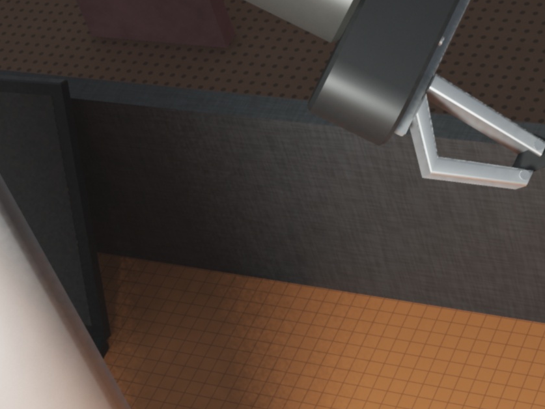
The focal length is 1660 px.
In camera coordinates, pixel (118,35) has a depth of 271.2 centimetres.
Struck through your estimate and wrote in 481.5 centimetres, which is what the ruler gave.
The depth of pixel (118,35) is 481.5 centimetres.
